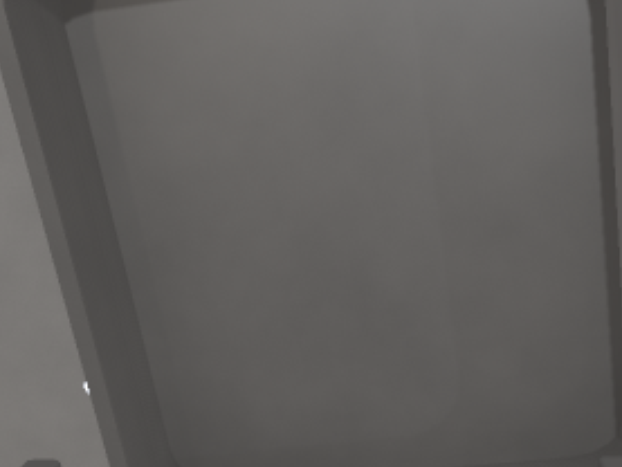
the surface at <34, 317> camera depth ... 316 mm
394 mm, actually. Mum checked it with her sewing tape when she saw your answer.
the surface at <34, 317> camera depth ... 394 mm
